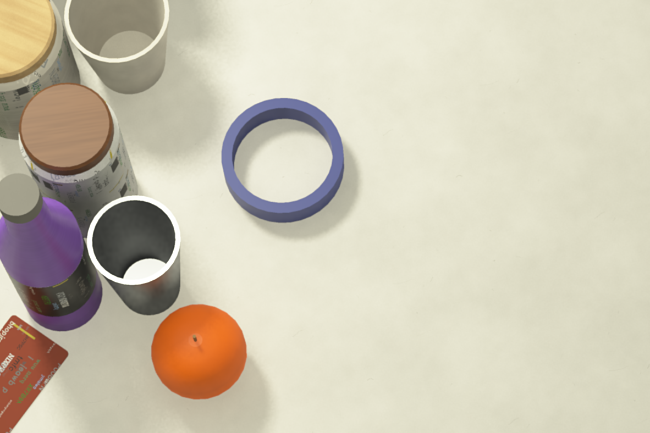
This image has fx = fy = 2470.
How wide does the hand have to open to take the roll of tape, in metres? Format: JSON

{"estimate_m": 0.09}

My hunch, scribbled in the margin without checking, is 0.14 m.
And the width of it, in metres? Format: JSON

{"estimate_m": 0.09}

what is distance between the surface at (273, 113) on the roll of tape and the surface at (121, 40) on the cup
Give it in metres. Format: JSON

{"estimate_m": 0.14}

